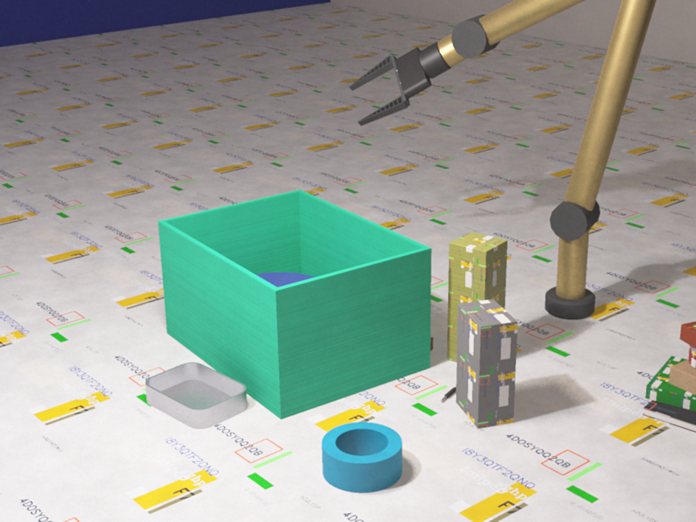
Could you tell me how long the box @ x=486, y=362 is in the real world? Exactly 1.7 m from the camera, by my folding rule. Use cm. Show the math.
Depth: about 170.0 cm (as stated)
Endpoints: (485, 427), (488, 300)
Apparent size = sqrt((488 - 485)^2 + (427 - 300)^2) = 127 px
Focal length: about 1120 px
Actual size = depth * apparent size / focal length = 170.0 * 127 / 1120 = 19.3 cm
